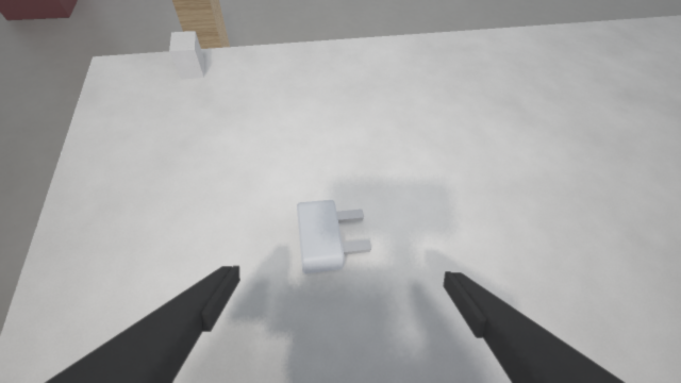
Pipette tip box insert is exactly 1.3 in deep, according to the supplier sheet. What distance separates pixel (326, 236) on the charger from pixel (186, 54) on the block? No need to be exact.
Estimated: 8 in.

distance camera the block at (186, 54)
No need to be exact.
About 10 in.

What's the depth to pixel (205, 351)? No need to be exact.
It's about 6 in away.

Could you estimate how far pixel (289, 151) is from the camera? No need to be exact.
It's 9 in away.

